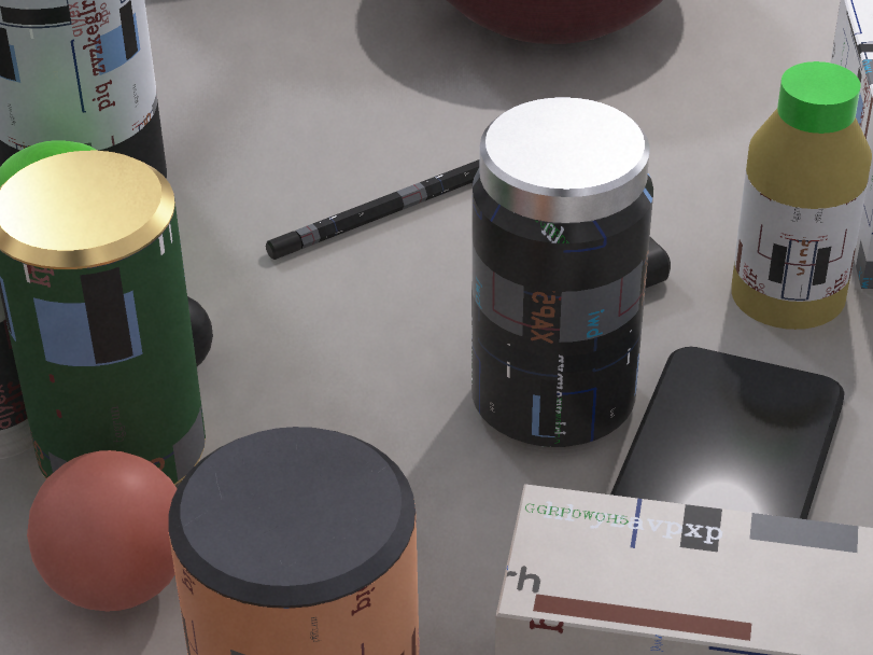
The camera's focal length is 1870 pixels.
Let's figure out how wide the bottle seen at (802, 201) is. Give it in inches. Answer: I'd say 1.8in.
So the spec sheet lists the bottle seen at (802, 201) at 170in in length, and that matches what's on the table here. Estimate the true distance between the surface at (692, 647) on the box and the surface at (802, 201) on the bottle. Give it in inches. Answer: It's about 9.5in.
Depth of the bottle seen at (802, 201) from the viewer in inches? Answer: About 28.8in from the camera.
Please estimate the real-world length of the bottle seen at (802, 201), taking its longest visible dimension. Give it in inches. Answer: Roughly 4.3in. The 170in figure must have the wrong number or unit.
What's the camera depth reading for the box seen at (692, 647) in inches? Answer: Approximately 22.1in.
